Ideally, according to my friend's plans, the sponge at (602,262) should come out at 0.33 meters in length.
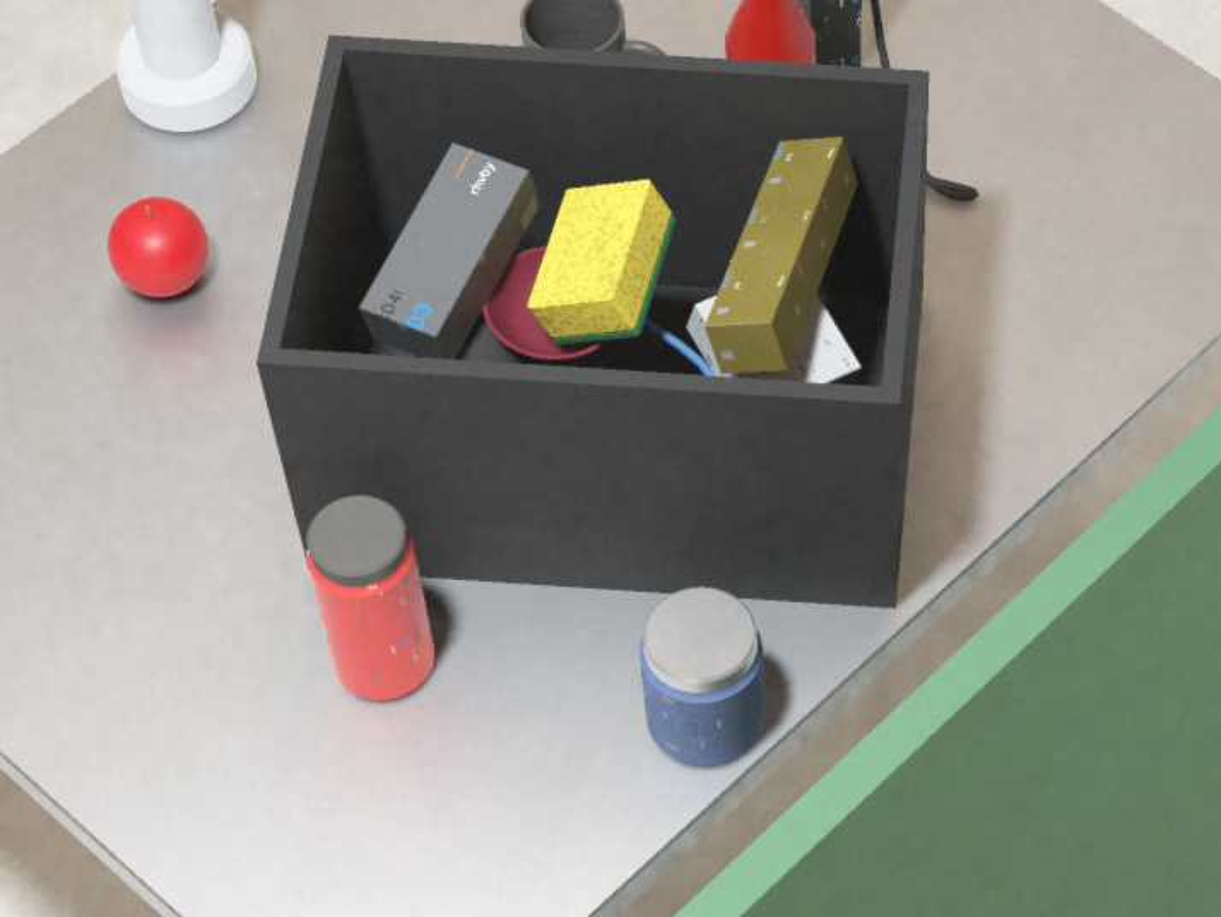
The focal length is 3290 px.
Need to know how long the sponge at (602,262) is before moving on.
0.1 meters.
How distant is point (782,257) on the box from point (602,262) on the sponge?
0.11 meters.
